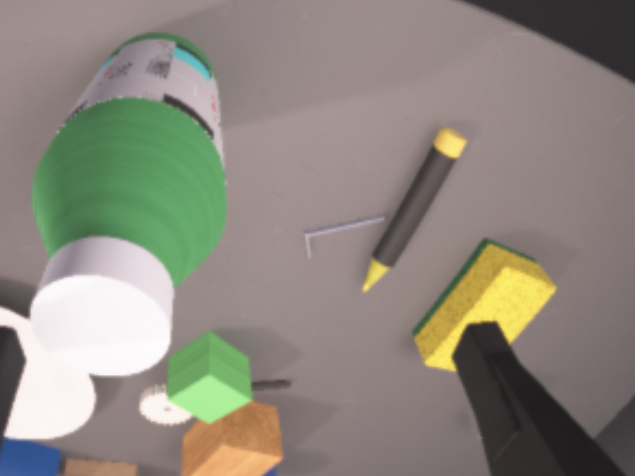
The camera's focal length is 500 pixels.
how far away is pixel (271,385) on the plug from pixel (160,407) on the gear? They're about 8.4 cm apart.
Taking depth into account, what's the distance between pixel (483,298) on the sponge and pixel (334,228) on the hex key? About 10.4 cm.
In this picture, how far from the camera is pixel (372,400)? About 39.3 cm.
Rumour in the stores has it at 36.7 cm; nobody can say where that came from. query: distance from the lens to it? Maybe 39.3 cm.
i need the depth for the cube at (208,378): It's about 28.5 cm away.
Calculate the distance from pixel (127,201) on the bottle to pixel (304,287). Straight line: 20.7 cm.
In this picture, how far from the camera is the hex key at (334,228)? About 28.1 cm from the camera.
